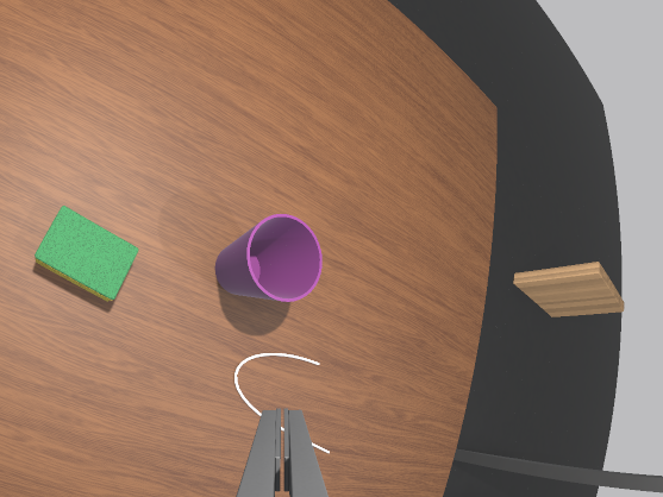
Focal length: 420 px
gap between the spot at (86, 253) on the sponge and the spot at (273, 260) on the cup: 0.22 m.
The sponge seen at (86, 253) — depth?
0.362 m.
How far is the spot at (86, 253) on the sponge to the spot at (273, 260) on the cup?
I get 0.22 m.
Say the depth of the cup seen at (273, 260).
0.505 m.
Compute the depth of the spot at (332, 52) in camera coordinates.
It's 0.681 m away.
